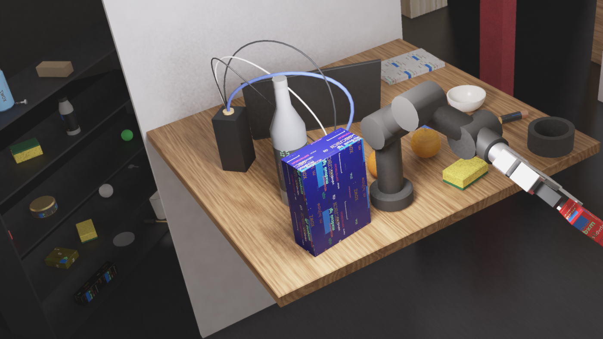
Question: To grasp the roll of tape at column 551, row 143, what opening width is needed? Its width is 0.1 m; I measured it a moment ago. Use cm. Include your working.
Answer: Real size = 10.0 cm (from the question)
There's nothing to calculate: the width is 10.0 cm.
